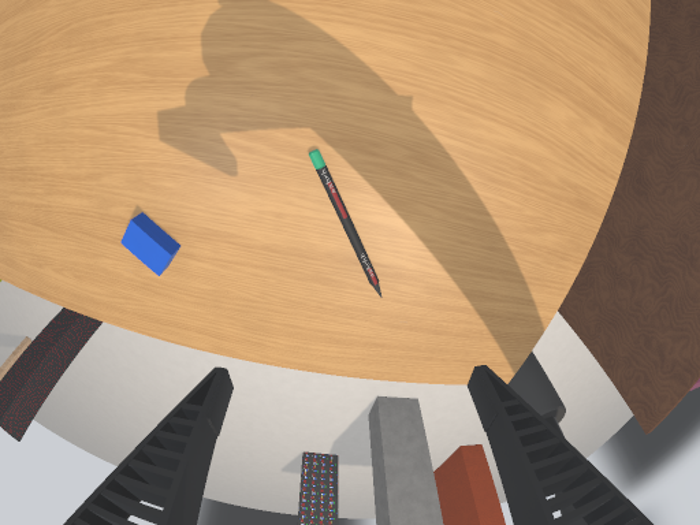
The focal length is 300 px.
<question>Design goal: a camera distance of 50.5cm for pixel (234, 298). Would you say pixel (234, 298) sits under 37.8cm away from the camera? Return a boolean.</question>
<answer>true</answer>
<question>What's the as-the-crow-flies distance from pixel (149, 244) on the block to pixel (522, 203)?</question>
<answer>~29.9cm</answer>
